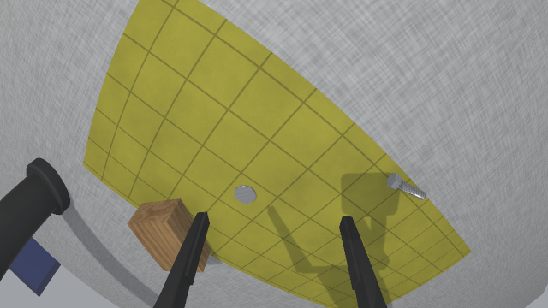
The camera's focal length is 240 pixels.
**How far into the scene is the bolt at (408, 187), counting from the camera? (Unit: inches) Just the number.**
7.2

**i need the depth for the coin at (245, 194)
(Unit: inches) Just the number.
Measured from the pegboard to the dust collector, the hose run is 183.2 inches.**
8.2

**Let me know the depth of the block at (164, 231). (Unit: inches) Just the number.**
7.8

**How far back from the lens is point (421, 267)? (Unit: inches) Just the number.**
10

